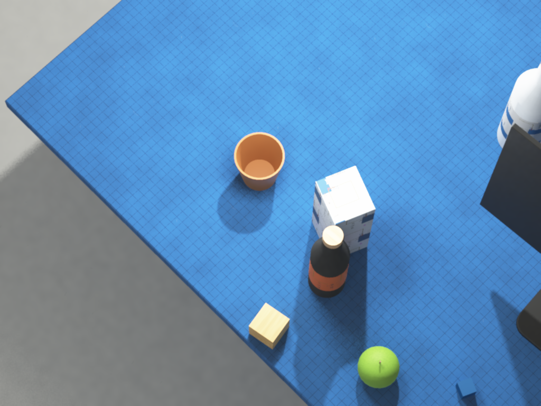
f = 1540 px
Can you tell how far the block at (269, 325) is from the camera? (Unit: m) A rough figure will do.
2.4 m
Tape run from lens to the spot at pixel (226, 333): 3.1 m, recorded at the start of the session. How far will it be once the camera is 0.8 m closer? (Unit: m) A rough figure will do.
2.3 m
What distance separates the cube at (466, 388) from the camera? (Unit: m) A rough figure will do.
2.4 m
